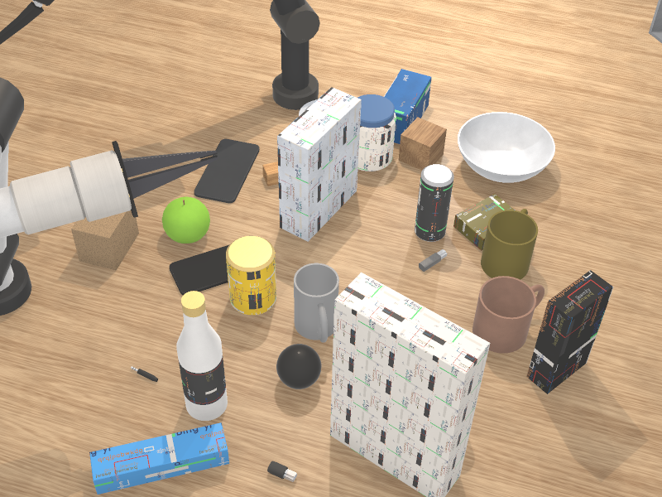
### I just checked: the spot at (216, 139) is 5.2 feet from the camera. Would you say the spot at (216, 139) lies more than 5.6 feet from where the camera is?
no

